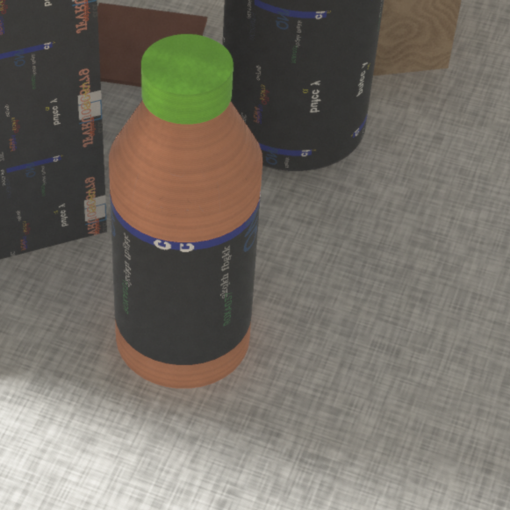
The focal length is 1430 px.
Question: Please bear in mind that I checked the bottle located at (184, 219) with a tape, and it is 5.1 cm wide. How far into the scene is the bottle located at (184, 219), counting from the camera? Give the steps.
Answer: Real size = 5.1 cm, as given
Edges: (111, 211), (259, 211)
Size in the image = 259 - 111 = 148 px
Depth = focal length · real size / size in the image = 1430 · 5.1 / 148 = 49.3 cm
